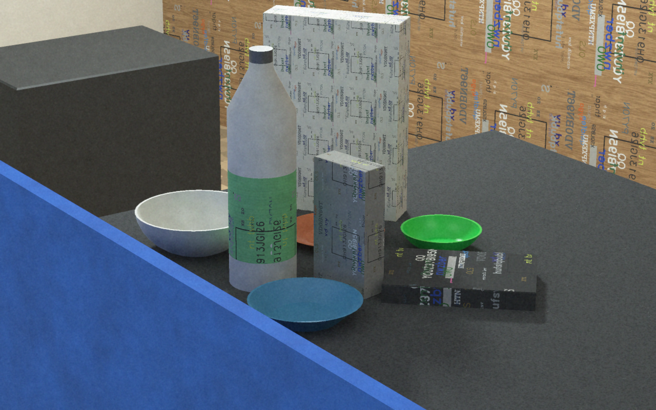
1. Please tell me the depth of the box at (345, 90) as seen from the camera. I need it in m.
approximately 2.41 metres
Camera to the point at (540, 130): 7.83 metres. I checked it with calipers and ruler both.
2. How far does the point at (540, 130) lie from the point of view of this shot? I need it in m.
7.83 metres
